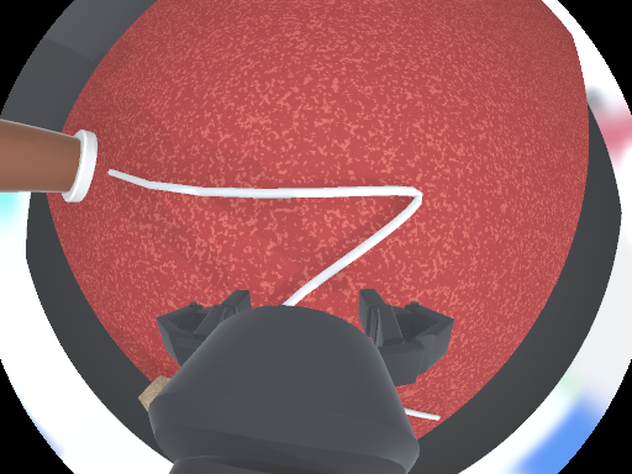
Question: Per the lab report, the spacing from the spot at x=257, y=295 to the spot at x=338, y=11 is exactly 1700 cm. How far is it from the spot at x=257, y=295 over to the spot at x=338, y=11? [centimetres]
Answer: 1700 cm can't be right. It looks like about 25.7 cm.

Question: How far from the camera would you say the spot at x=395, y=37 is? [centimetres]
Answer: Approximately 11.5 cm.

